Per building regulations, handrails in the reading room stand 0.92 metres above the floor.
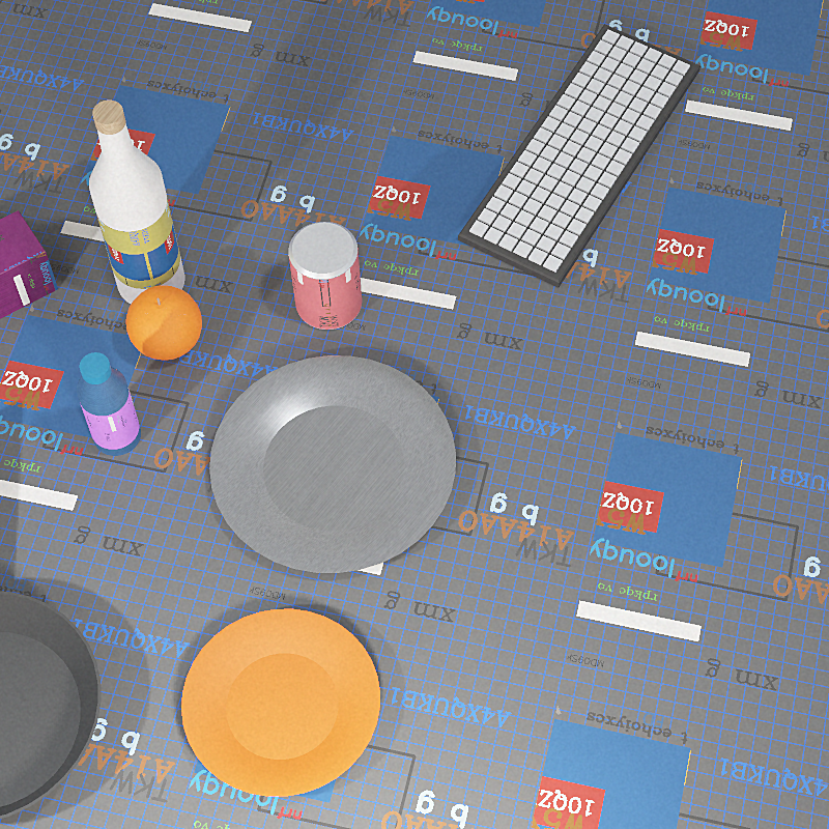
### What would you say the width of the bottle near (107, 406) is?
0.05 metres

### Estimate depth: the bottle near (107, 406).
1.94 metres

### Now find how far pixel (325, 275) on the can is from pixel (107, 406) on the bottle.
0.27 metres

